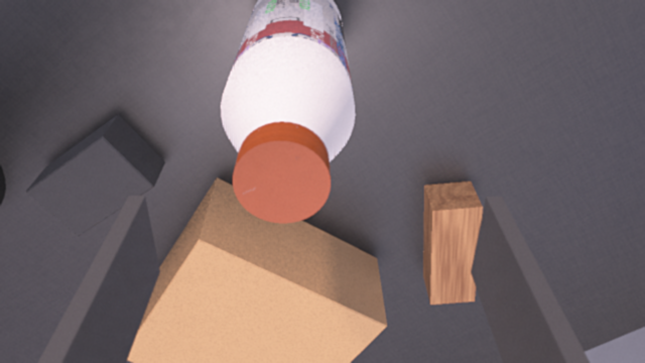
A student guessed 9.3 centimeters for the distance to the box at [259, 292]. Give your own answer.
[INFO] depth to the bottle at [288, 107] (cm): 17.4
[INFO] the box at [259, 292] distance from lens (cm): 31.5
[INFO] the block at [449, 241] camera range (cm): 34.3
